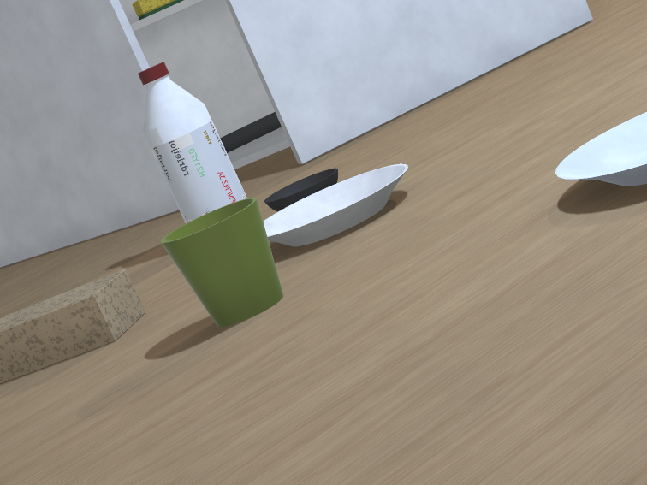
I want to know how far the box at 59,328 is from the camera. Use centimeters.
around 125.4 centimeters
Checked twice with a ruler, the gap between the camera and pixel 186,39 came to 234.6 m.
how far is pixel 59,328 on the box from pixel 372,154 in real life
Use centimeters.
around 51 centimeters
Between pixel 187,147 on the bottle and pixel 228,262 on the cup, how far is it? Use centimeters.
around 45.7 centimeters
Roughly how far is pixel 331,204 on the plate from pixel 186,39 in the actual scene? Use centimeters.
around 102.8 centimeters
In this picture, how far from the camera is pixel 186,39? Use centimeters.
234.6 m can't be right. It looks like about 234.6 centimeters.
